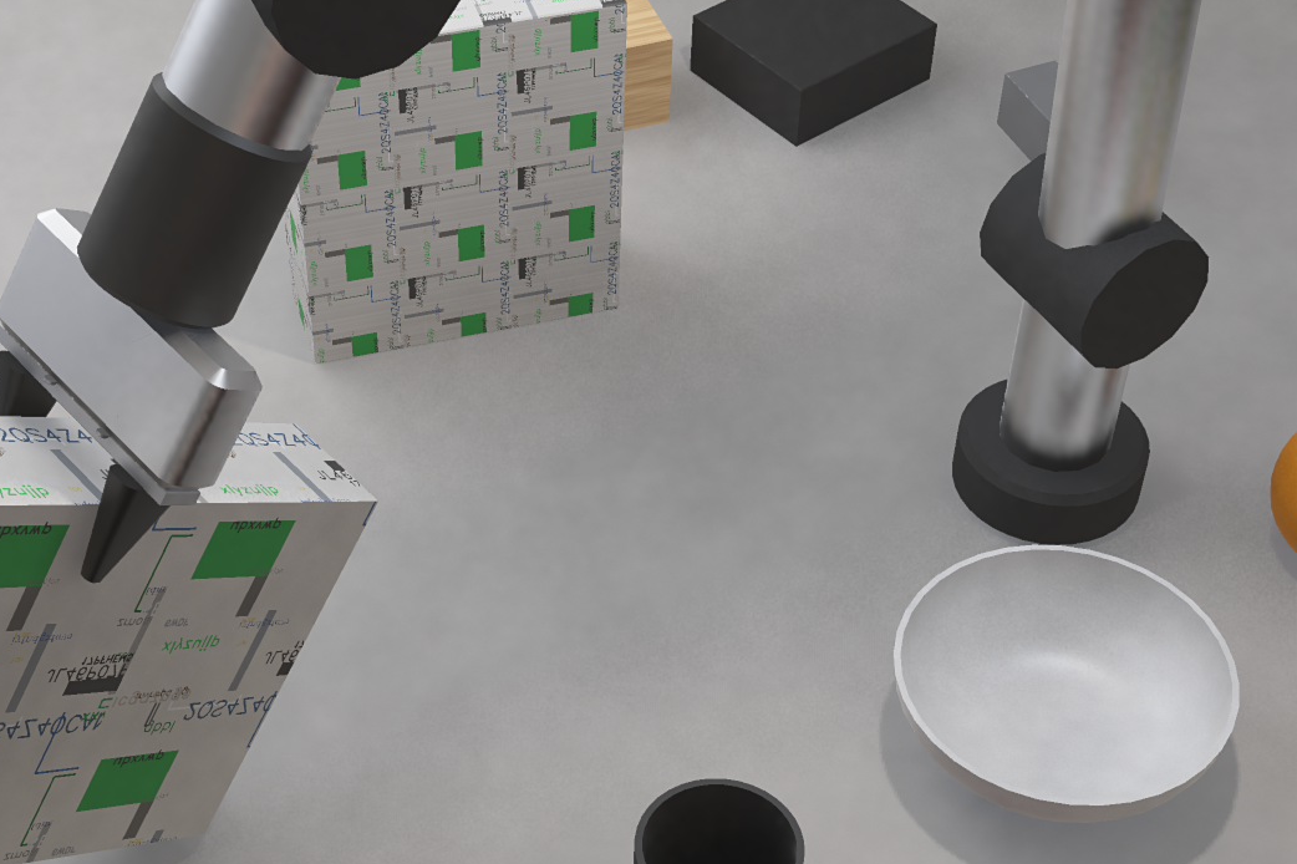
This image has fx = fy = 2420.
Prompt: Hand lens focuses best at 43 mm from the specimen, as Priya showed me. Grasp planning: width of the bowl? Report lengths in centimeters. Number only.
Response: 15

